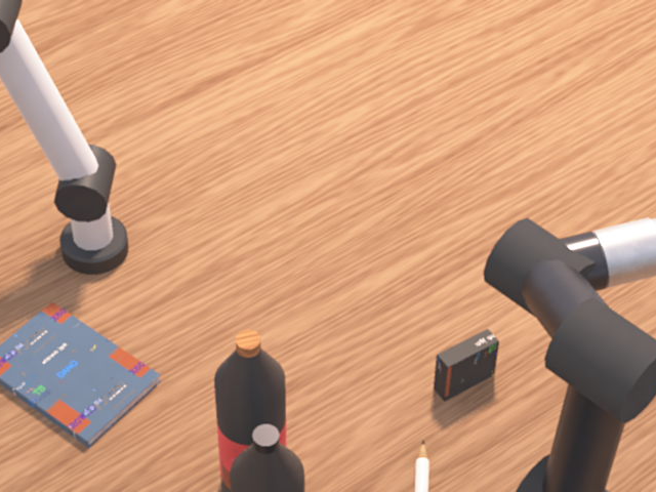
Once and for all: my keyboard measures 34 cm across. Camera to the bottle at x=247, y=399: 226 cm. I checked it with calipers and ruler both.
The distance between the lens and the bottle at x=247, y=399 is 226 cm.
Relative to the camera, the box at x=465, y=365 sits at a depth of 258 cm.
